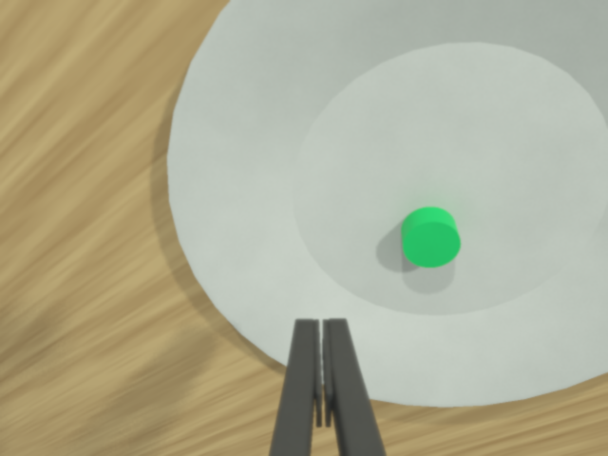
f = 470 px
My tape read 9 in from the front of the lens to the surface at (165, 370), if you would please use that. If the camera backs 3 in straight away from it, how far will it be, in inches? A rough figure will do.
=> 12 in
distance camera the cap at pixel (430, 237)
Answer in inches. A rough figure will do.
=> 6 in
